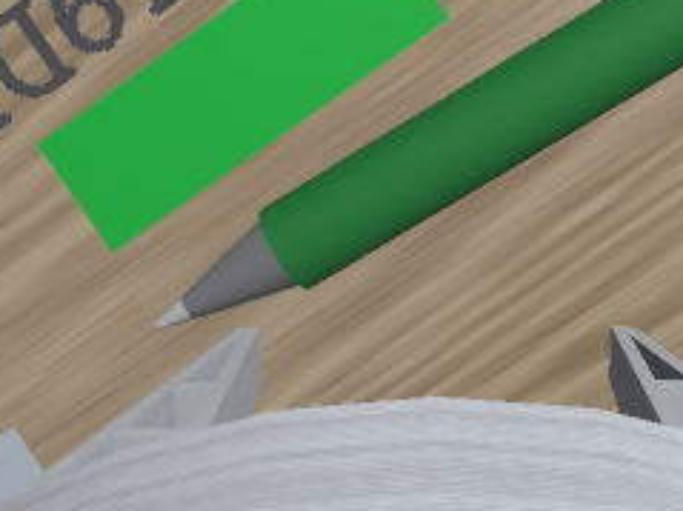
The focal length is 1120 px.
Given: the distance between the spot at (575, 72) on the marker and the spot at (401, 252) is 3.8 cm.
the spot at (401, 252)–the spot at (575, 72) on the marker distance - 3.8 cm
